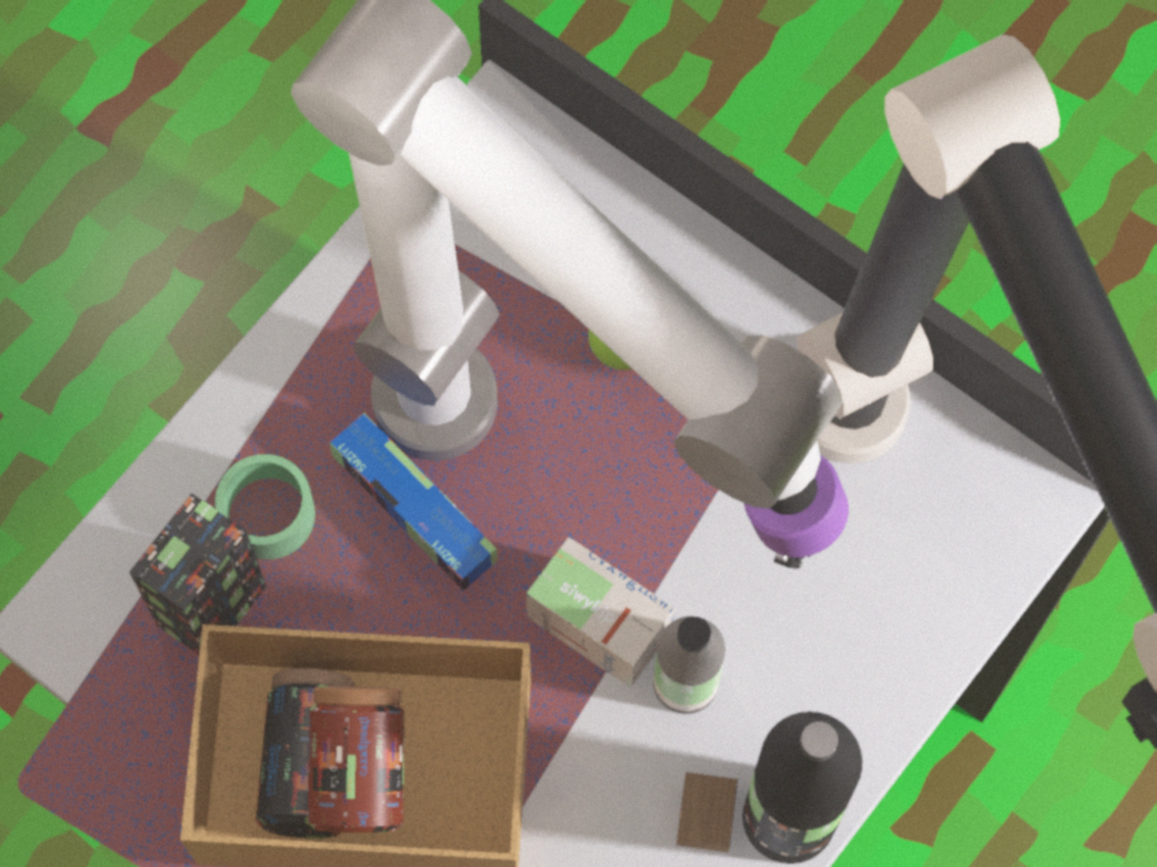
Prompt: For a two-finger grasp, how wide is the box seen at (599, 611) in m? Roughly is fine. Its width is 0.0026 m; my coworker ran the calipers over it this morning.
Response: It looks closer to 0.1 m, so I'd double-check that 0.0026 m.

